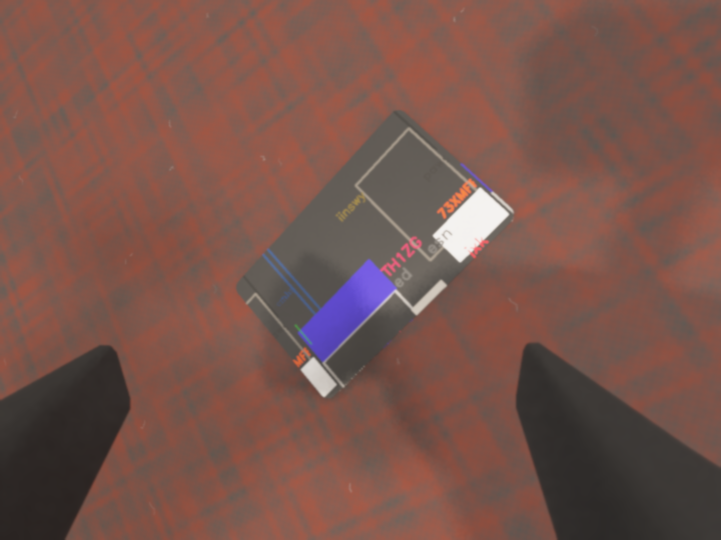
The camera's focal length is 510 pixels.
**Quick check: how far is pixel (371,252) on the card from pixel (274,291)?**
Approx. 3.8 cm

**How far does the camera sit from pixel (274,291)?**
Approx. 18 cm

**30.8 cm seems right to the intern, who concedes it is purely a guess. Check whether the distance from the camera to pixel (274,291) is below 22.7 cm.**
Yes

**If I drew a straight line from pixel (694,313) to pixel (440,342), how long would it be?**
Approx. 7 cm

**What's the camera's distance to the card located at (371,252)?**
Approx. 16.9 cm

